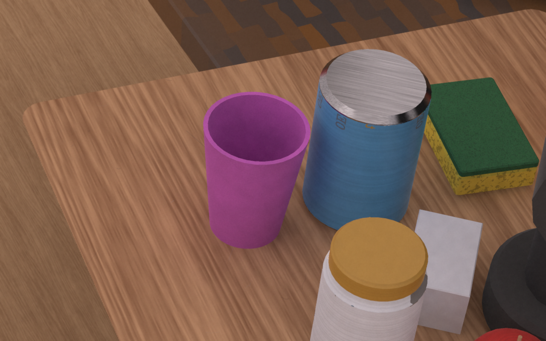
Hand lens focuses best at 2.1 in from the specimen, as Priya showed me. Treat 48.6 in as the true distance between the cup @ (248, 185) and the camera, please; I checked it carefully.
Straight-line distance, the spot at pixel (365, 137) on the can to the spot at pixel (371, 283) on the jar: 6.2 in.
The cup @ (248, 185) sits 48.6 in from the camera.
